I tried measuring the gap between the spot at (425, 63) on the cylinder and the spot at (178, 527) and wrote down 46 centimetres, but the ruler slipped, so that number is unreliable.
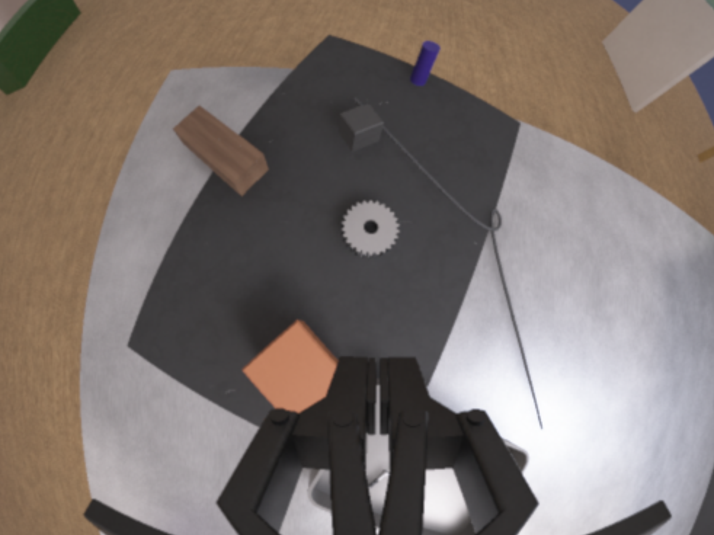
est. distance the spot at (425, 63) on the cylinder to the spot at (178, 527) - 52.7 centimetres
